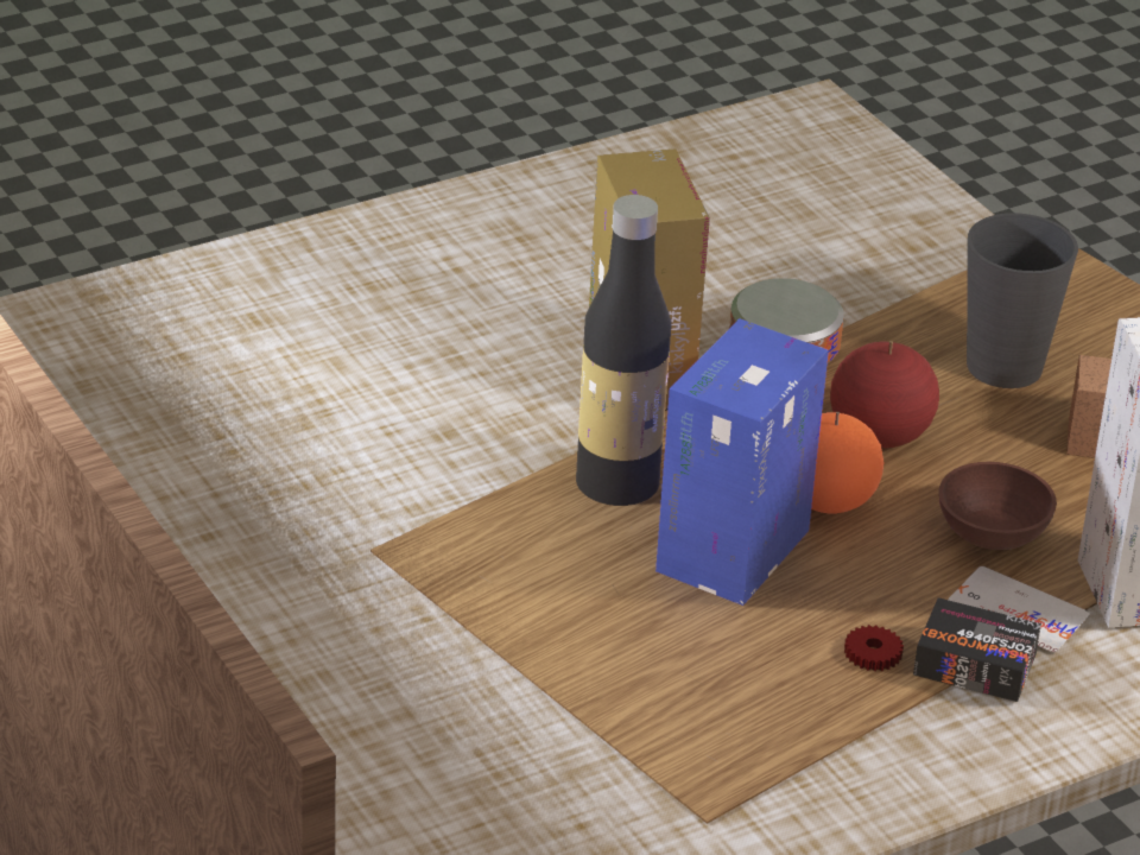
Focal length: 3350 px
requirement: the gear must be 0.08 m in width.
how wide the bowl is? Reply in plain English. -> Close to 0.08 m.
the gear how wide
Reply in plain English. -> Close to 0.04 m.
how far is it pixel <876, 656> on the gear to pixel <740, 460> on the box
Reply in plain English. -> Close to 0.16 m.
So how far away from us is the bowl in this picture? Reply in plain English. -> 2.38 m from the camera.
